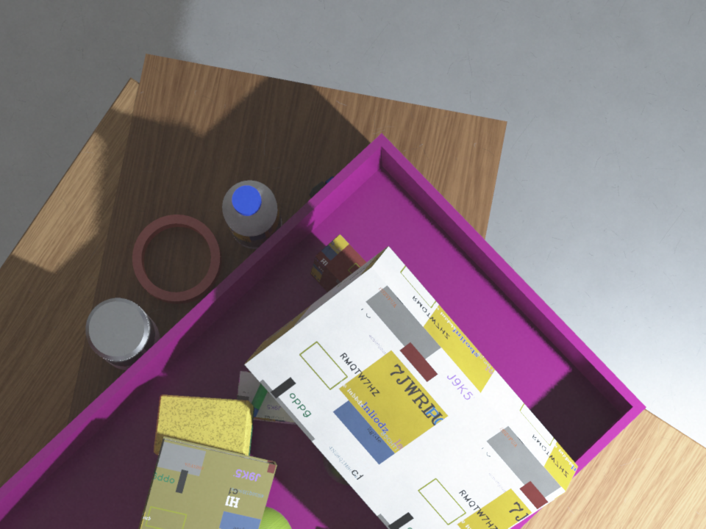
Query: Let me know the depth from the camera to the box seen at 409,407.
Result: 2.25 meters
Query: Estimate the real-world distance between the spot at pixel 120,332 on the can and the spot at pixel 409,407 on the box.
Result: 0.32 meters
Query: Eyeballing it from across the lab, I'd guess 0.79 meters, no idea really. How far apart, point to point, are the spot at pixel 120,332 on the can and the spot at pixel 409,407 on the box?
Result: 0.32 meters
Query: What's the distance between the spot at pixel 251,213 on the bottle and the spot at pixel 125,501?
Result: 0.36 meters
